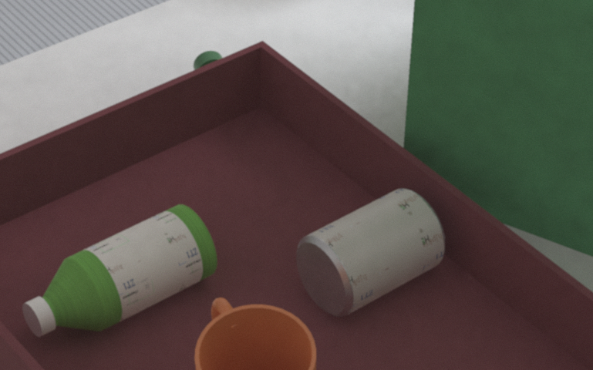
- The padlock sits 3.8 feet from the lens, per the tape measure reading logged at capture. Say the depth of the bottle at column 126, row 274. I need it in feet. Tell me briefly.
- Depth: 4.4 feet.
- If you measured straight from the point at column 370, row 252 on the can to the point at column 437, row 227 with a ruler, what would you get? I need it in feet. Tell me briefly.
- Looks like 0.2 feet.
